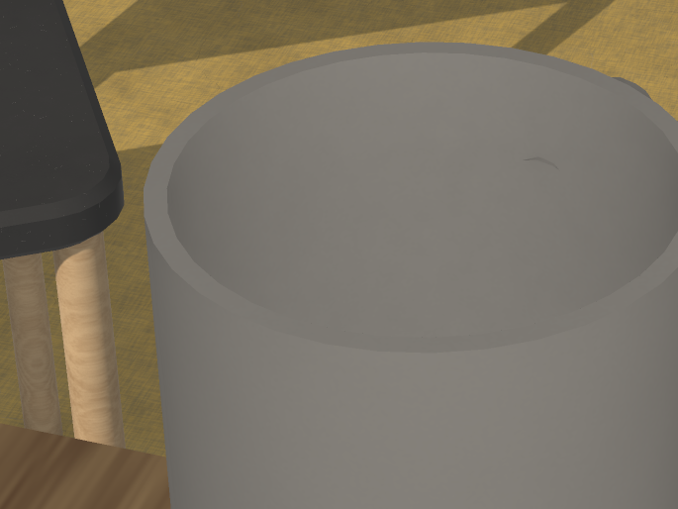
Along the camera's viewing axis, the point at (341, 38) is 2.387 m out.
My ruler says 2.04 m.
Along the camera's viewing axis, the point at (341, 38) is 2.04 m out.
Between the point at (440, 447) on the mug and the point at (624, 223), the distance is 0.052 m.
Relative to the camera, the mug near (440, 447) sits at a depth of 0.256 m.
